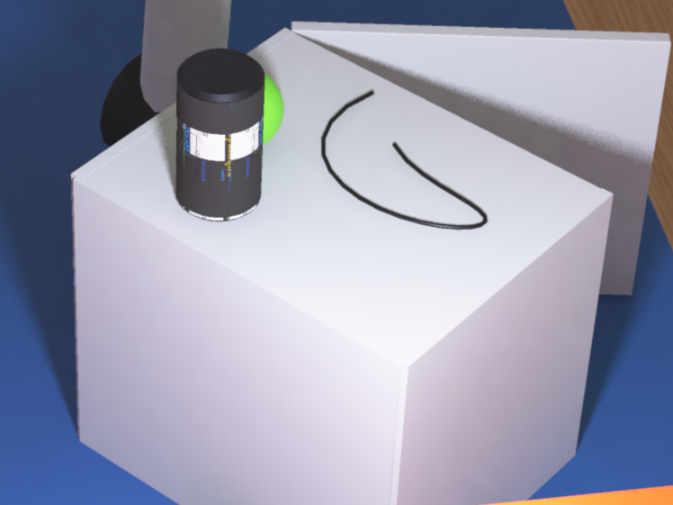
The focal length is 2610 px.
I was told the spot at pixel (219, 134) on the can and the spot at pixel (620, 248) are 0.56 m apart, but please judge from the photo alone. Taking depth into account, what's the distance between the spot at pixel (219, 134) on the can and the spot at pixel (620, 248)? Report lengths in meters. 0.54 m.
